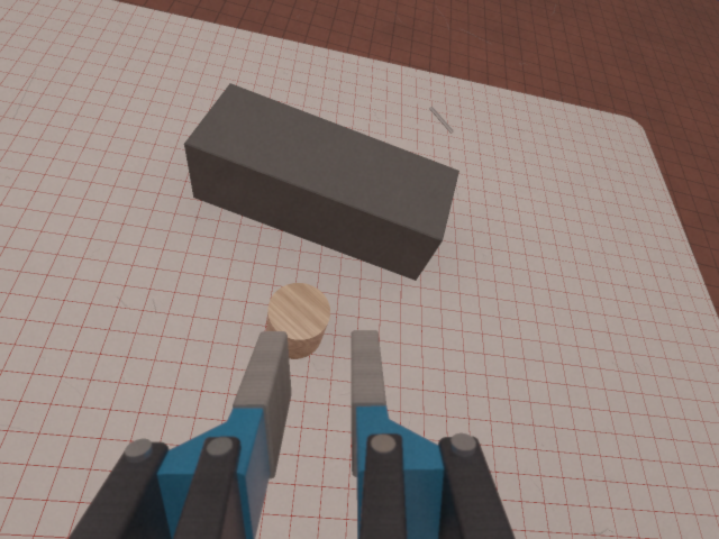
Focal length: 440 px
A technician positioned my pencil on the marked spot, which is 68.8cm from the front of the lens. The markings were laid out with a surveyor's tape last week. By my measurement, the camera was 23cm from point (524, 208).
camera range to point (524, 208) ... 23cm.
